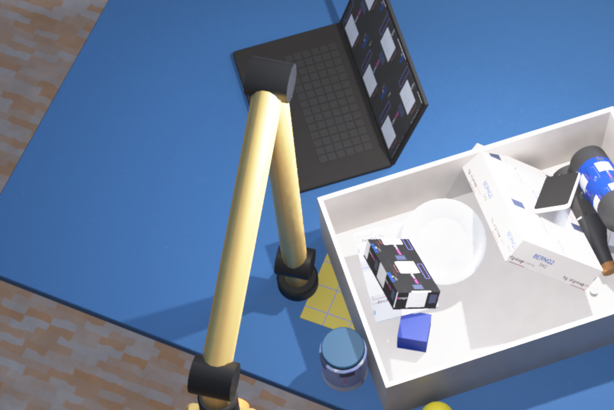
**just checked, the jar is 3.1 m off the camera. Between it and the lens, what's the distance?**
3.1 m.

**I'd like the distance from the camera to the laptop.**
The camera is 3.48 m from the laptop.

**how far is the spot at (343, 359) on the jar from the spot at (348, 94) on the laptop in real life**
0.68 m

